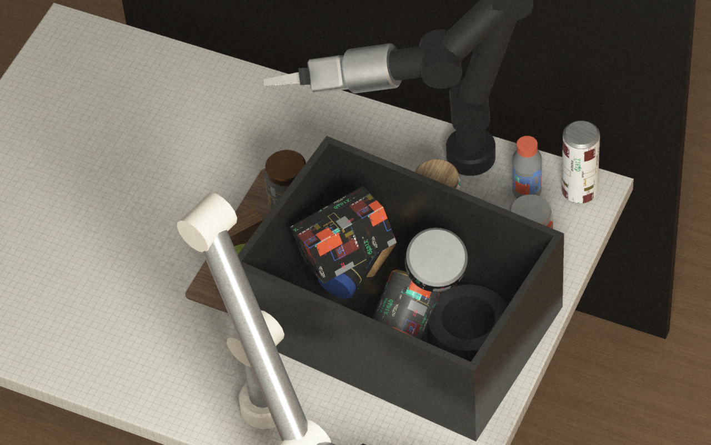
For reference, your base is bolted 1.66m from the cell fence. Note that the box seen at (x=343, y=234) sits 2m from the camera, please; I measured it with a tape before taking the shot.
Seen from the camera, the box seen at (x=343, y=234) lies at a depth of 2m.
